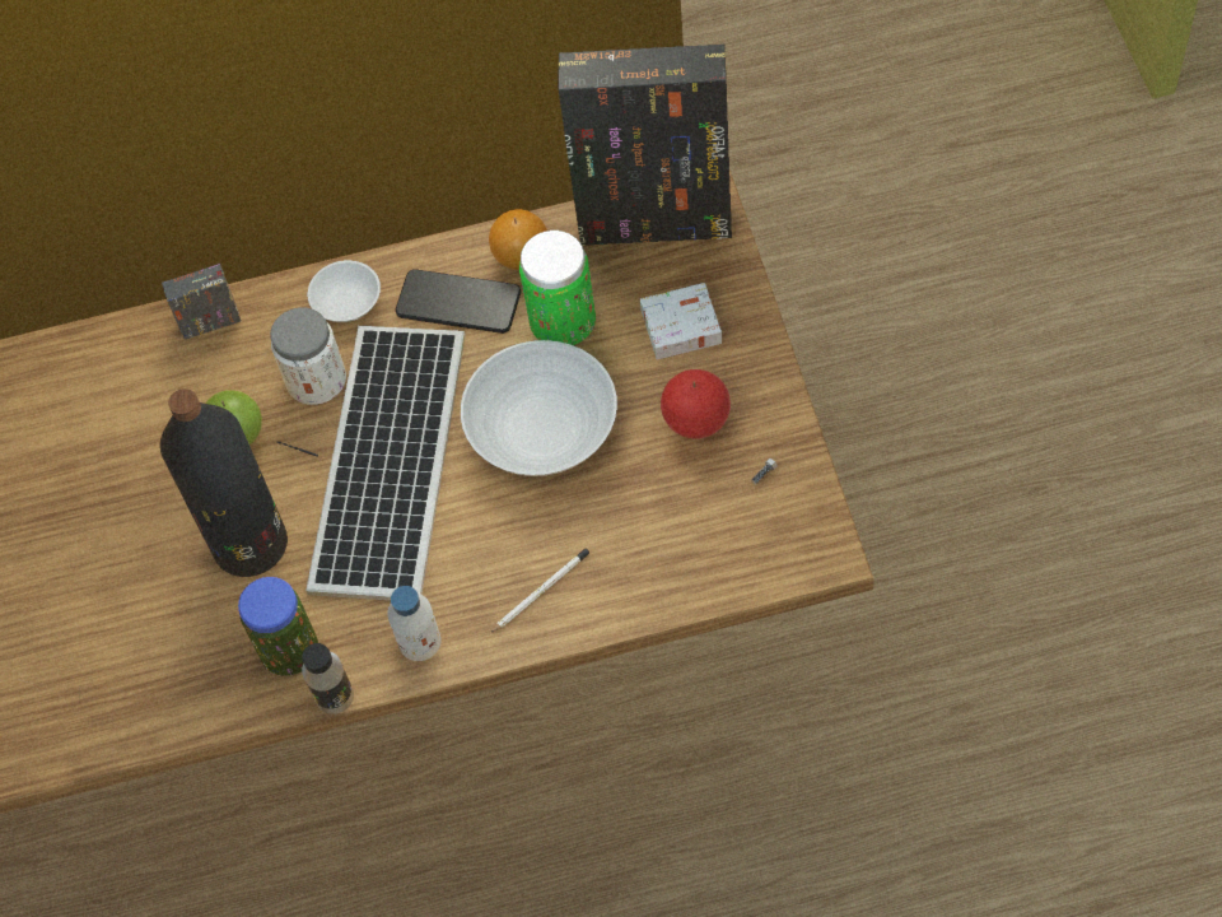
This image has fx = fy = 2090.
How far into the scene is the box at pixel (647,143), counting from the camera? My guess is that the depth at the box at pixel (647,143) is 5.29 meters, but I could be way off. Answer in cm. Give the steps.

Actual size ≈ 18.5 cm
Edges: (567, 149), (727, 141)
Apparent size = sqrt((727 - 567)^2 + (149 - 141)^2) = 160 px
Distance = focal length * actual size / apparent size = 2090 * 18.5 / 160 = 241.7 cm
